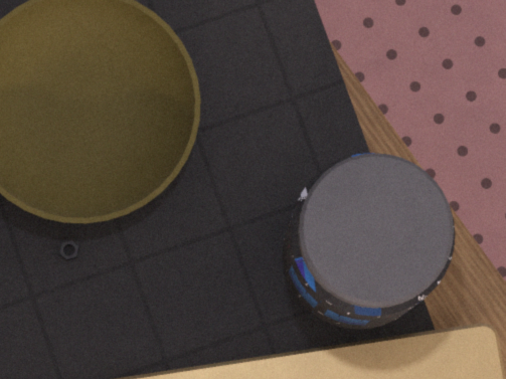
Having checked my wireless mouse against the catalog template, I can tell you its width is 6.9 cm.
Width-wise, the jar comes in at 8.2 cm.
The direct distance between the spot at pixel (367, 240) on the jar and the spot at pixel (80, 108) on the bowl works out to 20.4 cm.
